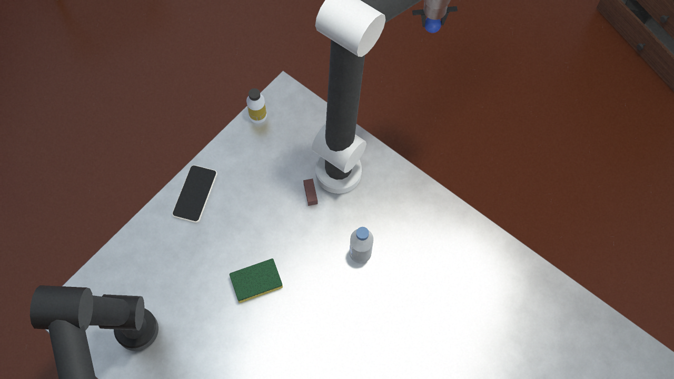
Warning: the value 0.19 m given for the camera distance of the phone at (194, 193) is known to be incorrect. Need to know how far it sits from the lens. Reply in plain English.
Roughly 1.97 m from the viewpoint.
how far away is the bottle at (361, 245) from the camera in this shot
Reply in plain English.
I'd estimate 1.81 m.
